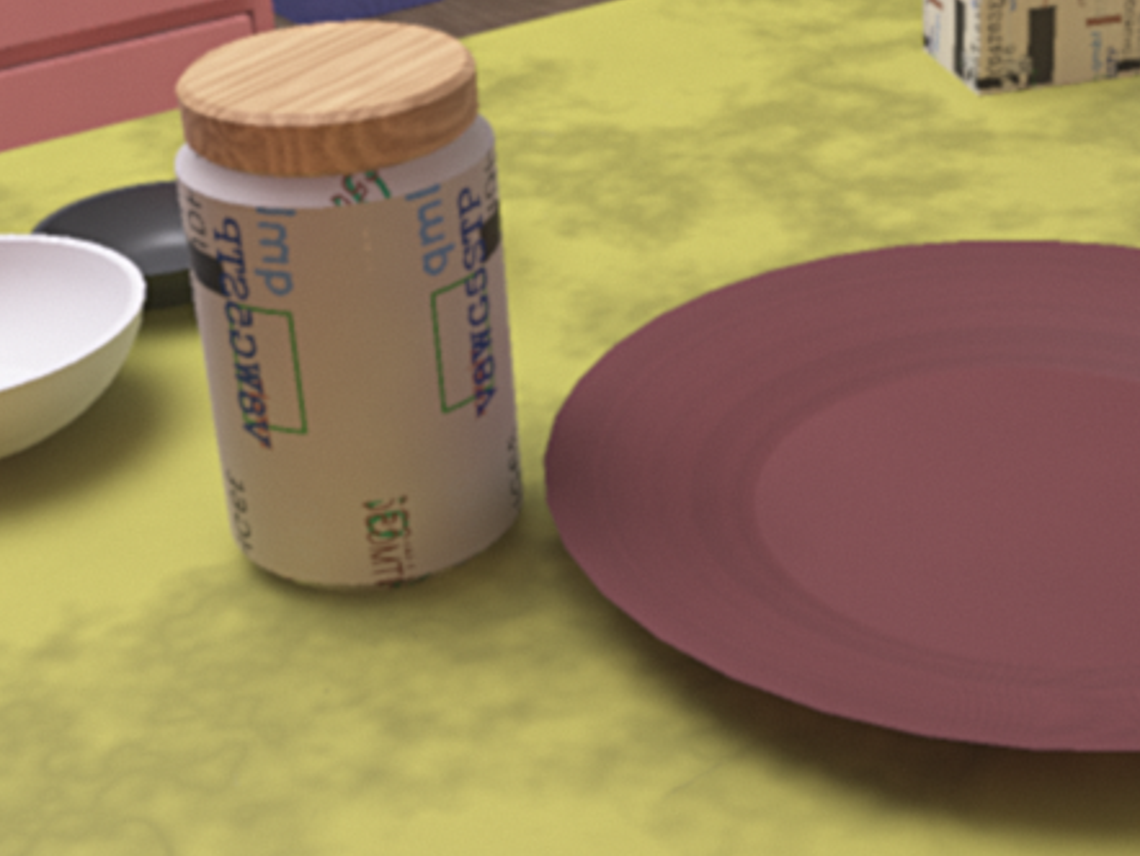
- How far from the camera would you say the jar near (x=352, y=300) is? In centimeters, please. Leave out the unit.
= 45.5
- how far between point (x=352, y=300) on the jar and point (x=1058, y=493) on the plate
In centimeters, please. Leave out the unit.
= 18.5
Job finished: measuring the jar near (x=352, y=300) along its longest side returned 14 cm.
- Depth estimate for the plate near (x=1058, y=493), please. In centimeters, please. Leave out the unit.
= 53.3
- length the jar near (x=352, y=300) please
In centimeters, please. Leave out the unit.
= 14
